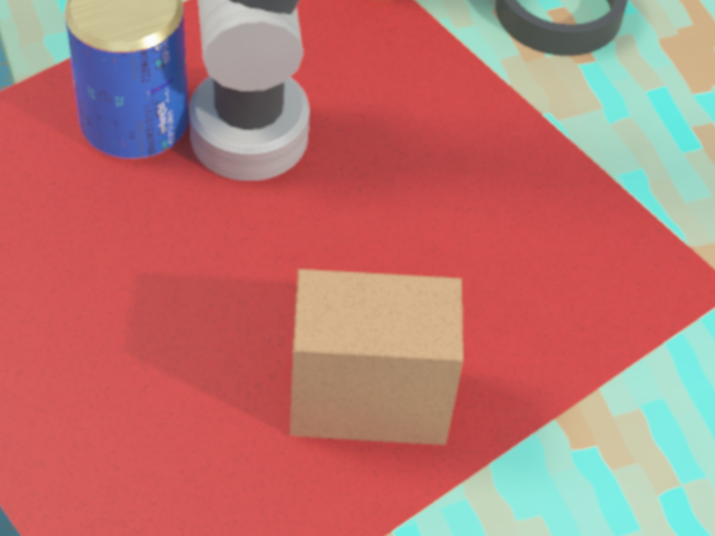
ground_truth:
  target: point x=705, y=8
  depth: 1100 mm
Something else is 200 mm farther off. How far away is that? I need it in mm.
1300 mm

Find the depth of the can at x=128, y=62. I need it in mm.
907 mm

